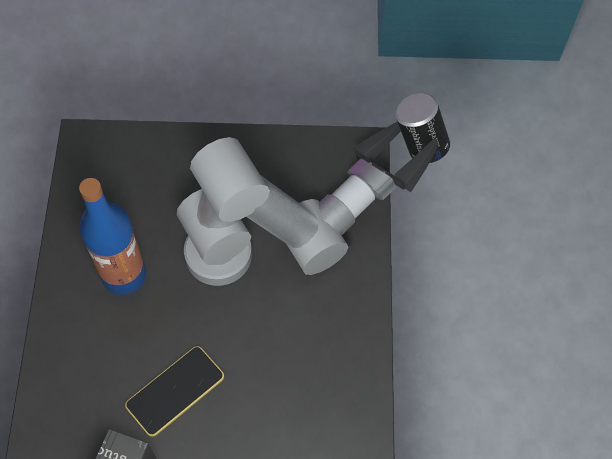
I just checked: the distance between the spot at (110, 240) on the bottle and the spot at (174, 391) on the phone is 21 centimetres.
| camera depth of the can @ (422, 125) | 125 centimetres. |
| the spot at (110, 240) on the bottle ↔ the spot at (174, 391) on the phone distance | 21 centimetres. |
